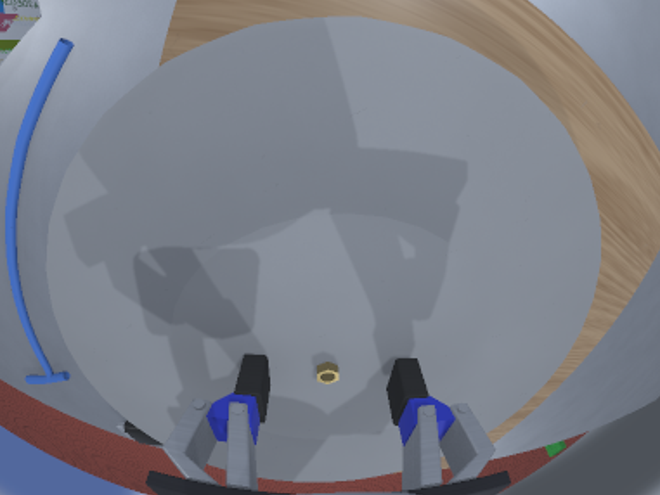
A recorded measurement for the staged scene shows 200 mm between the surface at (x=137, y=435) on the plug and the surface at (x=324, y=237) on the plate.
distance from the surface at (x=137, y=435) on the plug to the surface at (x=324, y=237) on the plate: 200 mm
